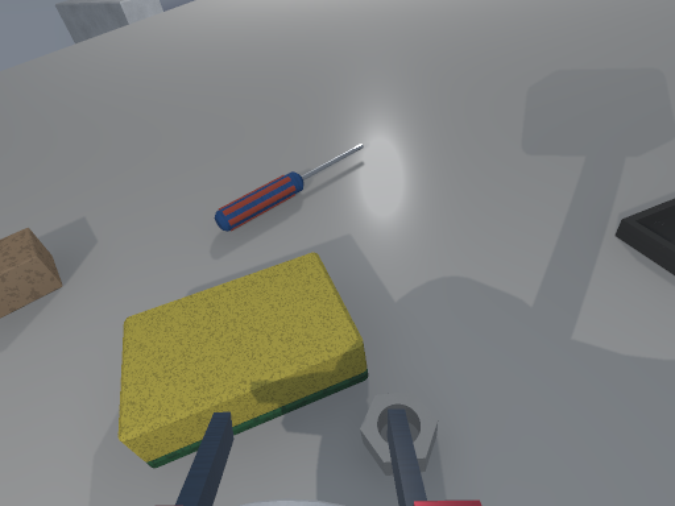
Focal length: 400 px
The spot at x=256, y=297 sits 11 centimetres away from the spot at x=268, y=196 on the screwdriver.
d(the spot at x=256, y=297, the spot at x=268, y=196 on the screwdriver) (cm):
11
